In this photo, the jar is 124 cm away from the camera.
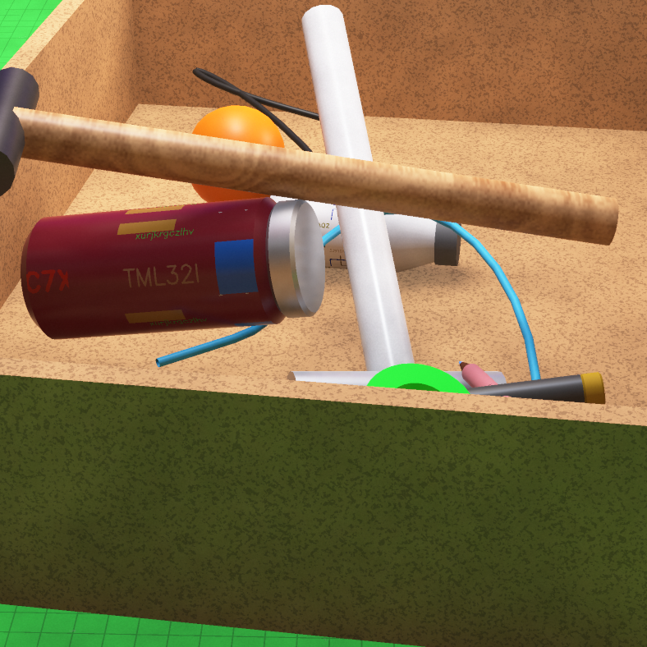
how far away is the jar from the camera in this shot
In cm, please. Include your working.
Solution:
Distance ≈ 124.0 cm (given)
Answer: 124.0 cm
